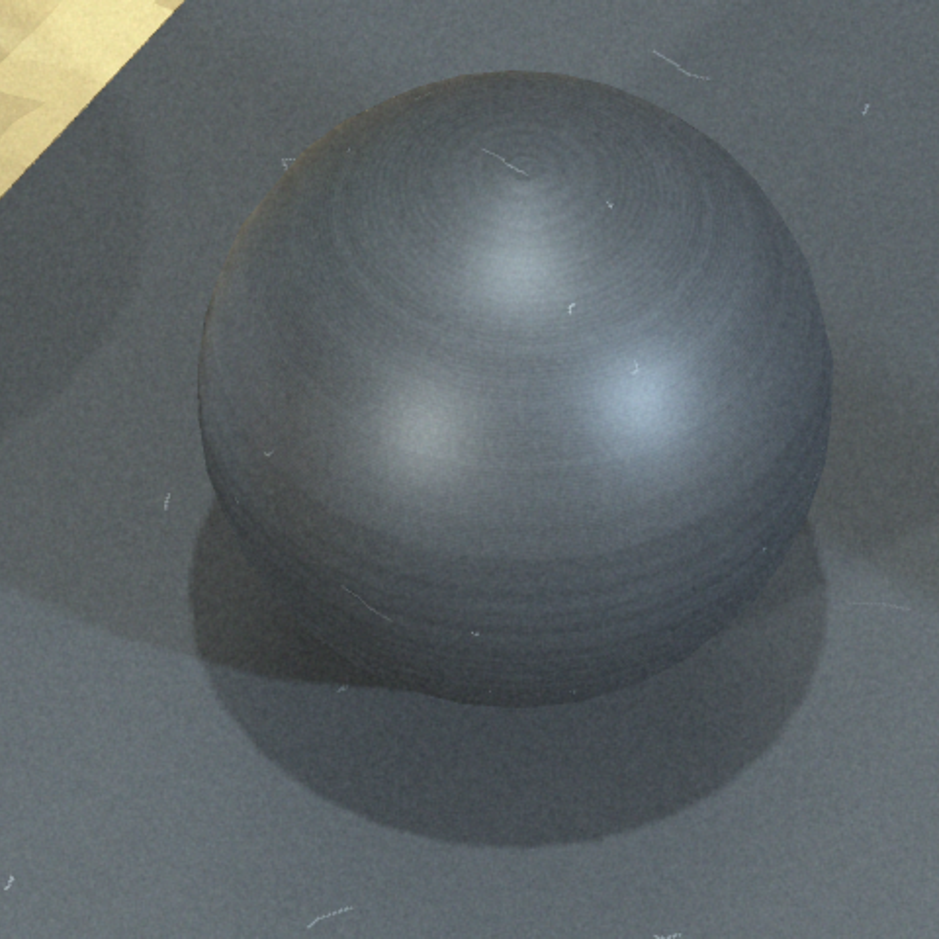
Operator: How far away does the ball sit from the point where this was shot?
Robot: It's about 48.7 centimetres away.
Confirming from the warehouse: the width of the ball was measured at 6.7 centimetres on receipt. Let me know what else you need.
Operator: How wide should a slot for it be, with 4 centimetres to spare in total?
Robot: That would be 10.7 centimetres.
